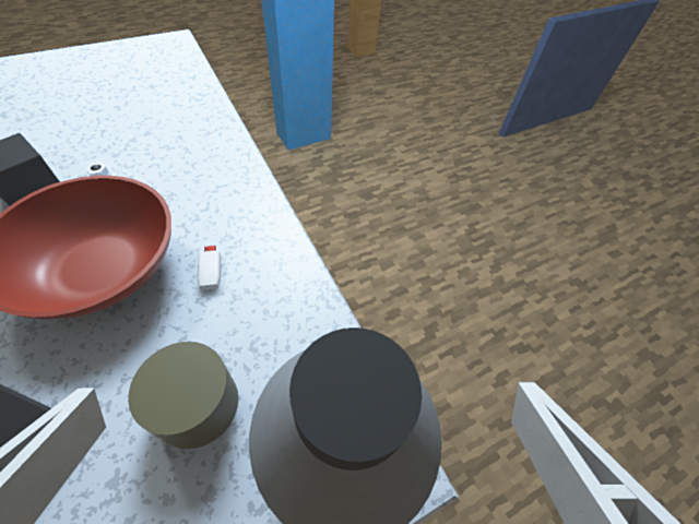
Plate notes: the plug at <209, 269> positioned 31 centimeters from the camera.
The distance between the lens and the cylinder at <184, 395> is 22 centimeters.
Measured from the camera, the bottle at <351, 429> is 10 centimeters away.
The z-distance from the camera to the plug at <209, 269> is 31 centimeters.
